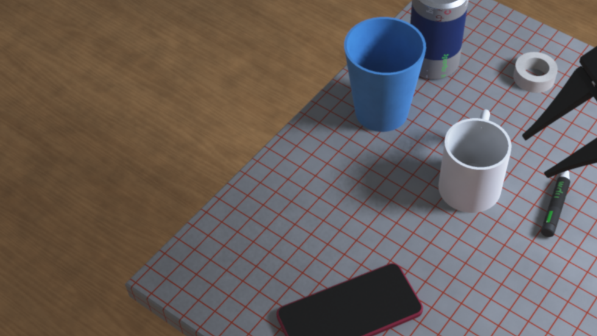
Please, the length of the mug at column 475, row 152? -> 11 cm
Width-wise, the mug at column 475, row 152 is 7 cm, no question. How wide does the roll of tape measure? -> 5 cm
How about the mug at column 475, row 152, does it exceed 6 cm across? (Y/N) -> Y
